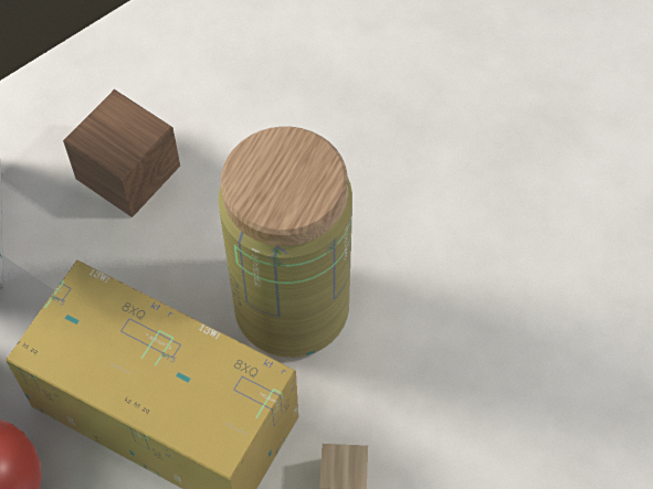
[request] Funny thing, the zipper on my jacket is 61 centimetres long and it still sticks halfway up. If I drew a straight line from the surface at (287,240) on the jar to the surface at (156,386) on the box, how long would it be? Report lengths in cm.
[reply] 11
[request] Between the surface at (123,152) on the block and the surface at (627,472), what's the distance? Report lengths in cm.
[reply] 33.9
